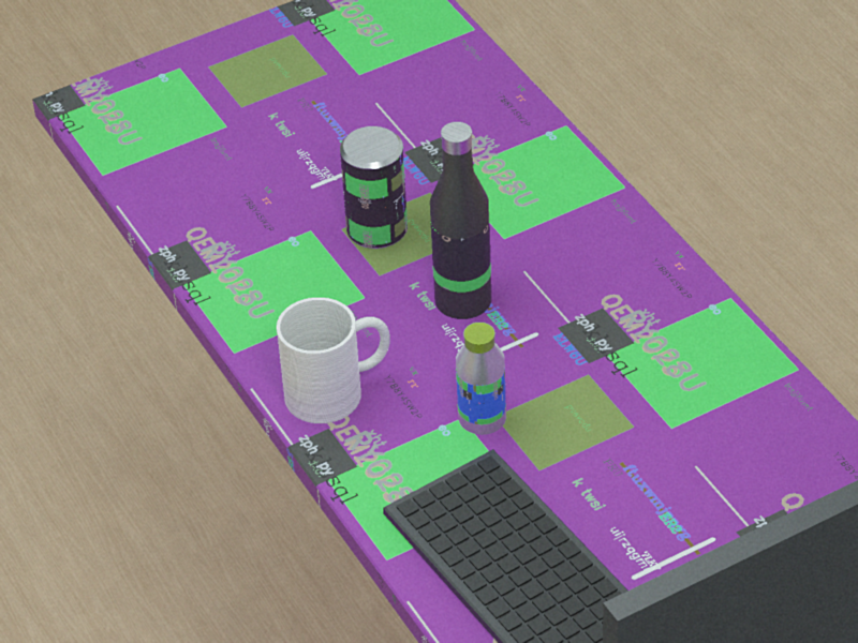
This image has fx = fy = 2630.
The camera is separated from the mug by 8 feet.
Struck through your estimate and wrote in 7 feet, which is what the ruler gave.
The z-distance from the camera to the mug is 7 feet.
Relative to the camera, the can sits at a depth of 7 feet.
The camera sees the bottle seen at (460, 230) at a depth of 7 feet.
